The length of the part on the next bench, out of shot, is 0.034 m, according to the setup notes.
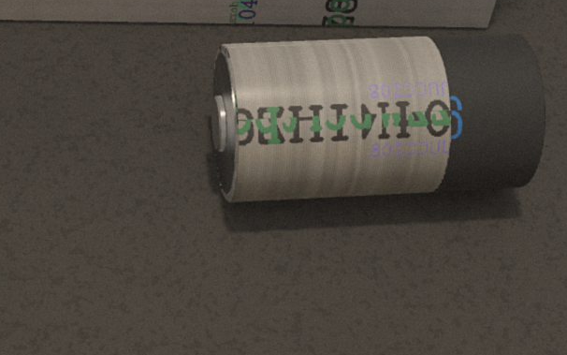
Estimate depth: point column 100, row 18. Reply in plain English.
Looks like 0.254 m.
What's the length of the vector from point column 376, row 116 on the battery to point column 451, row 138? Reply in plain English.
Just about 0.013 m.
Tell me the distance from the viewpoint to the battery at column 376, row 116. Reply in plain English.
The battery at column 376, row 116 sits about 0.217 m away.
